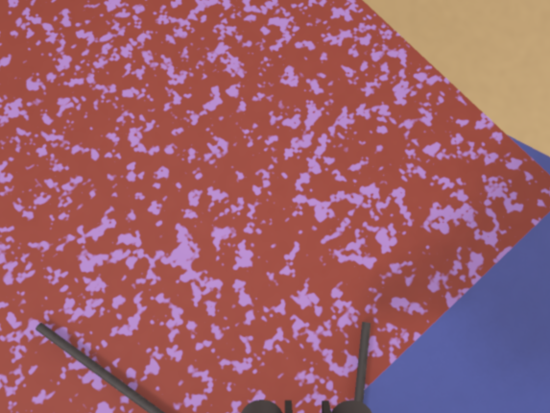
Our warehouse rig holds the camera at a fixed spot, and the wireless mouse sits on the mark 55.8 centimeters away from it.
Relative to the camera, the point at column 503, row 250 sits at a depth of 24.8 centimeters.
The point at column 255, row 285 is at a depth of 23.8 centimeters.
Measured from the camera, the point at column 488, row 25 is 129.7 centimeters away.
